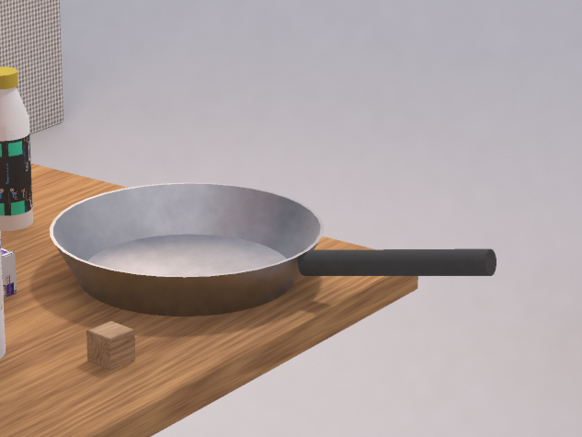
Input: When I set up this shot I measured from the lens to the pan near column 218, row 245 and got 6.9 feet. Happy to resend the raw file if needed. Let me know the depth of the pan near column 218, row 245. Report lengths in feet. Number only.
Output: 6.9
